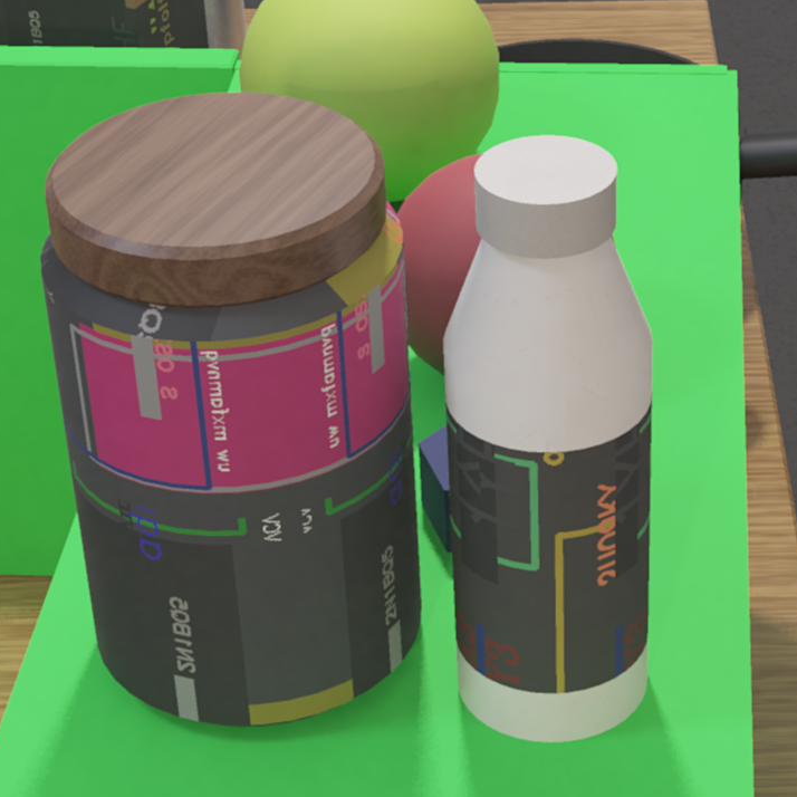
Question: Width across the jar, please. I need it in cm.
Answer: ~7.8 centimetres

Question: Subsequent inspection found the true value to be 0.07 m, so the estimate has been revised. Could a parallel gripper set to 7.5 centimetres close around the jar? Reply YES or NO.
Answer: YES

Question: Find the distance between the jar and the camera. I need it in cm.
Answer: ~46.1 centimetres

